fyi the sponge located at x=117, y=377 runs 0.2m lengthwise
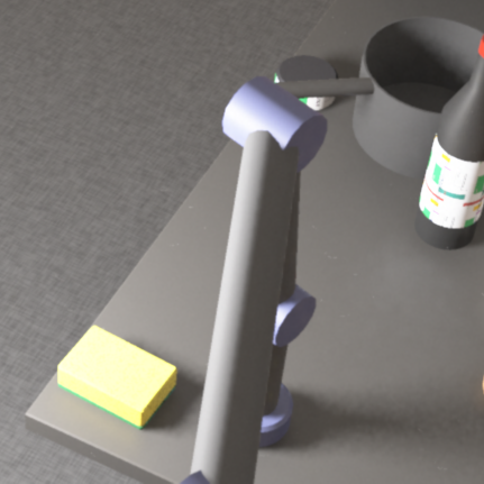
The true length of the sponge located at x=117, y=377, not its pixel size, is 0.2m.
